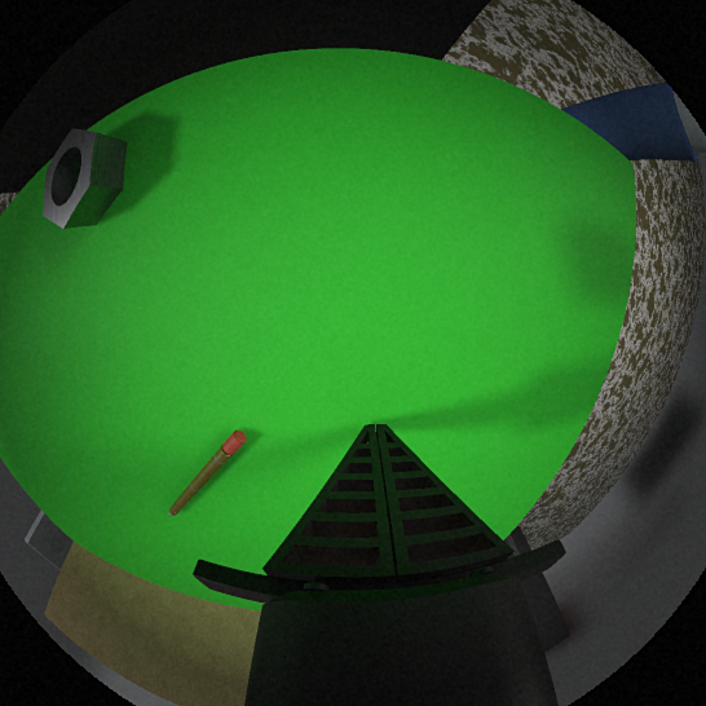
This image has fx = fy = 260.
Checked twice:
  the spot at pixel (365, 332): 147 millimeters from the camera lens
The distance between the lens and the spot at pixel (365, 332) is 147 millimeters.
